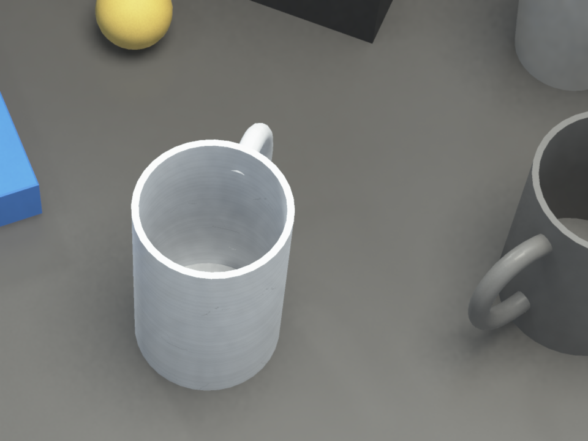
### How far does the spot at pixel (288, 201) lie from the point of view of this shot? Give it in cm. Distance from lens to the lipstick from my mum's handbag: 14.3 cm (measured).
The spot at pixel (288, 201) sits about 72.6 cm away.

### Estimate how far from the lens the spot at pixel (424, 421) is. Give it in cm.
The depth is 79.5 cm.

